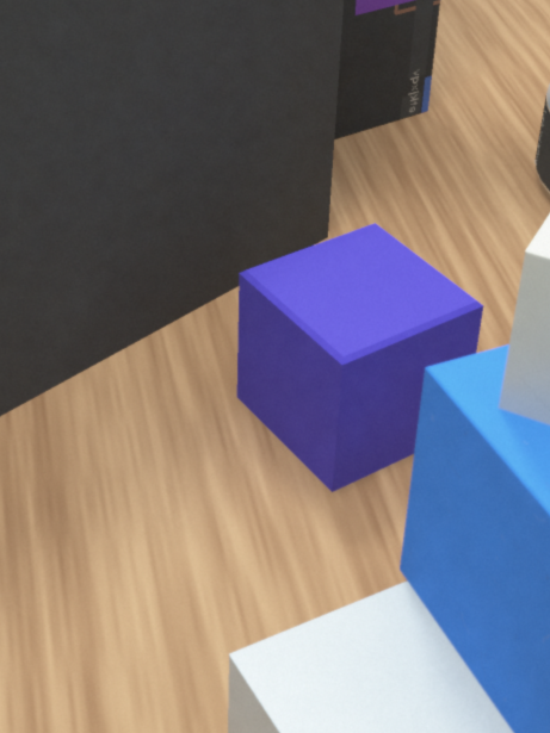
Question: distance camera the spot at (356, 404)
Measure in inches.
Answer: 13.8 in

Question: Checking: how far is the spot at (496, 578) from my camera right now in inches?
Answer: 9.6 in

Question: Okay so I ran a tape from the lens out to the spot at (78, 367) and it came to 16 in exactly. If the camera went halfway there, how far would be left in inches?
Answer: 8 in

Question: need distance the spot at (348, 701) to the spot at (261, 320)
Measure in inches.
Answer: 5.3 in

